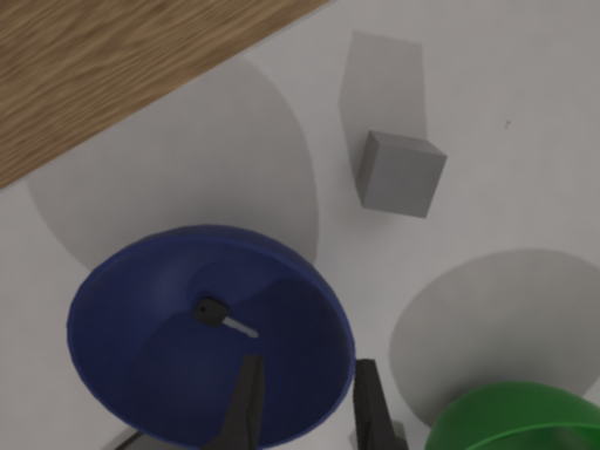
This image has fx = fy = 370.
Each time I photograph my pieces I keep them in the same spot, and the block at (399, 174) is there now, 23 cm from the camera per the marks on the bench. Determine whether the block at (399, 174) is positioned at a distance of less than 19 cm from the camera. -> no
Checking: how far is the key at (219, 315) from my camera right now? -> 32 cm
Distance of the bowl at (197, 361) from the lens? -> 33 cm
